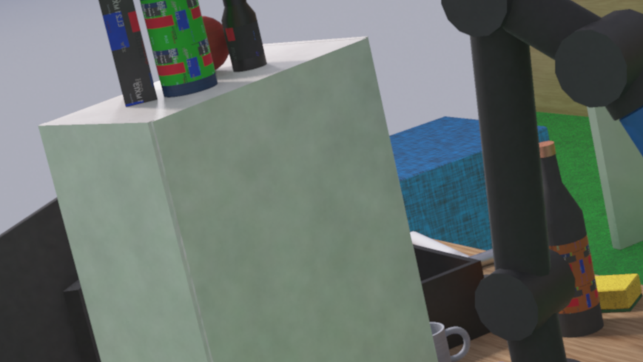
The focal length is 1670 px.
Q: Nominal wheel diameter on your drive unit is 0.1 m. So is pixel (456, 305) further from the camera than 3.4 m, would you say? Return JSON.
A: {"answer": false}
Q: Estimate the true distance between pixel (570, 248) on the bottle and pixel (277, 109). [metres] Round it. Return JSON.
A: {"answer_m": 0.7}
